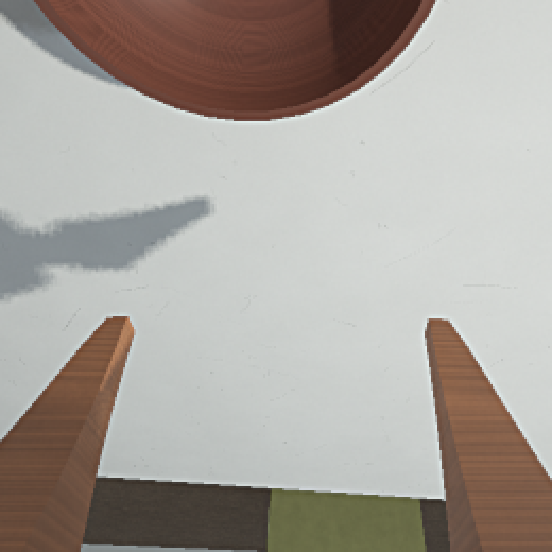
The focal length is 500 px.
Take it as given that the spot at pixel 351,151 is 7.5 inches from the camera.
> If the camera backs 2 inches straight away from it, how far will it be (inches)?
9.5 inches
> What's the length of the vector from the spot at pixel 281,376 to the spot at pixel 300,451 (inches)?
4.8 inches
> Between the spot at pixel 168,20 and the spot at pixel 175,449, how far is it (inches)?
14.2 inches
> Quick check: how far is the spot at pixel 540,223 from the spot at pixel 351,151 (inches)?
3.8 inches
